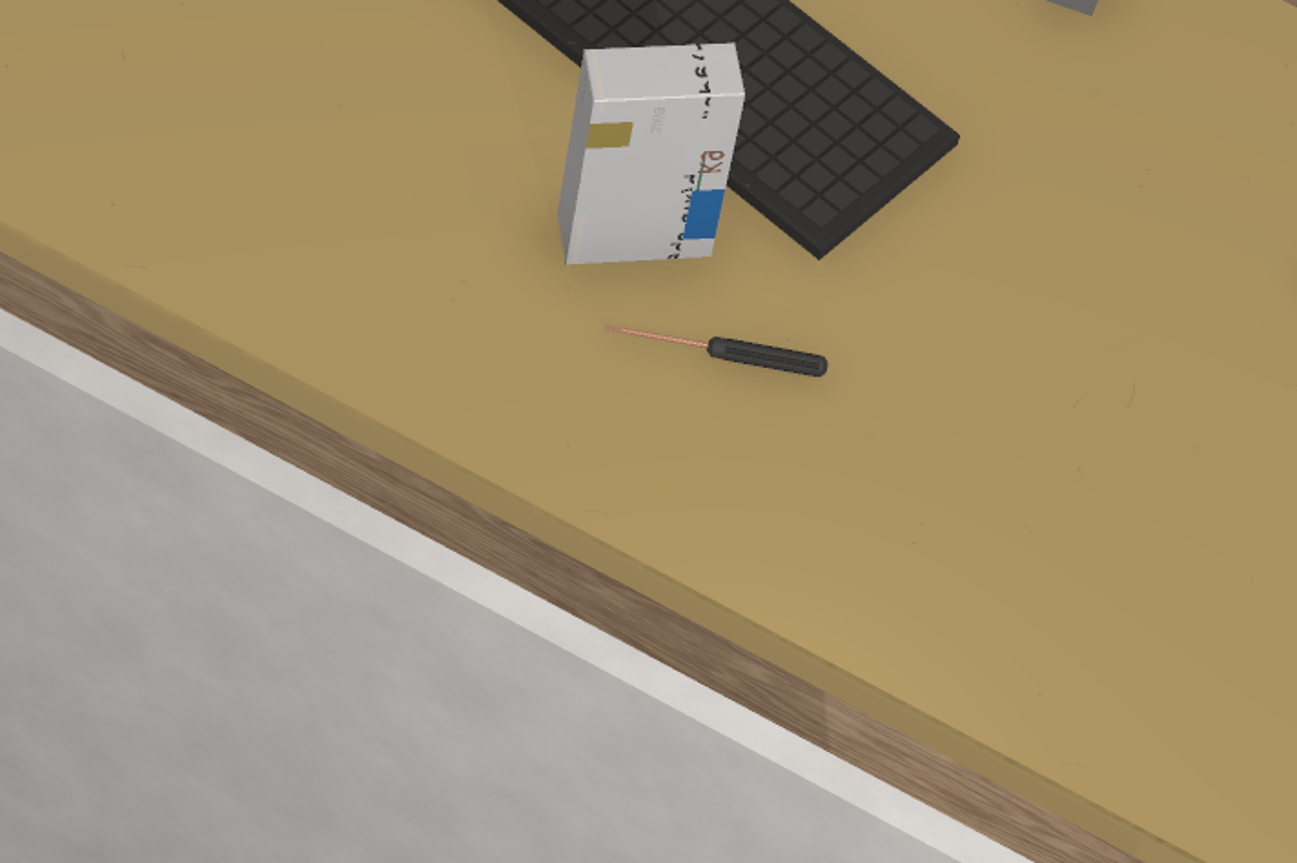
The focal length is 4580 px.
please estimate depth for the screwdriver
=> 2.69 m
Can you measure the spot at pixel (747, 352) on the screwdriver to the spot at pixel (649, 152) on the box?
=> 0.14 m
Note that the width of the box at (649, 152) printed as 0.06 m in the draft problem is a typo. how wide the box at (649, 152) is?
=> 0.09 m
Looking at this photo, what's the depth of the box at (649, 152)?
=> 2.65 m
